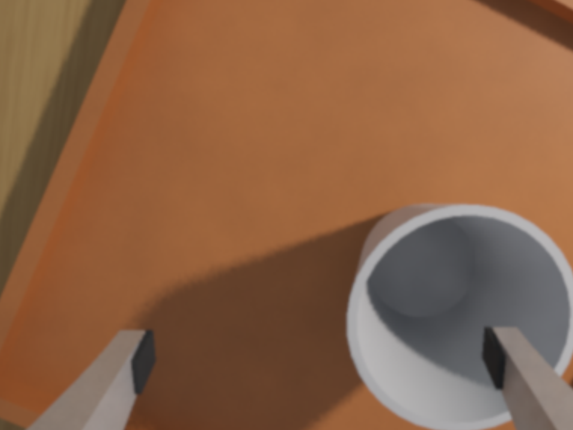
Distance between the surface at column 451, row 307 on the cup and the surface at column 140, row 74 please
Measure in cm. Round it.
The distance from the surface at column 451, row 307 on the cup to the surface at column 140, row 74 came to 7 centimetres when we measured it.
7 centimetres

